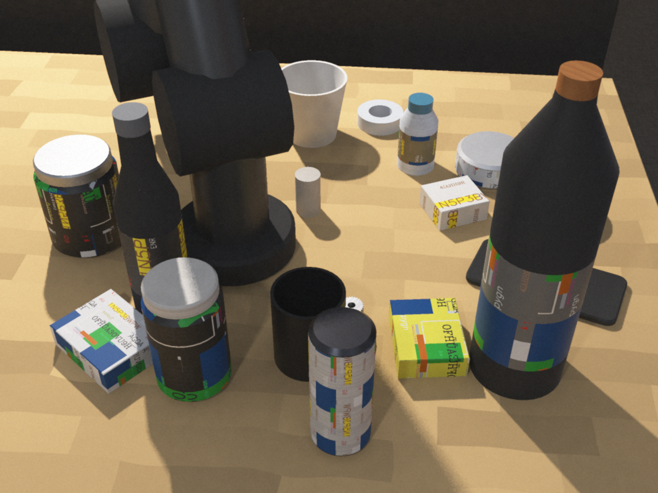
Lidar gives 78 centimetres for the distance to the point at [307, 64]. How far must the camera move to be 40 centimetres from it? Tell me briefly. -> It works out to 38 centimetres.
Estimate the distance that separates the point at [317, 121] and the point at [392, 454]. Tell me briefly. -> Between the point at [317, 121] and the point at [392, 454], the distance is 35 centimetres.
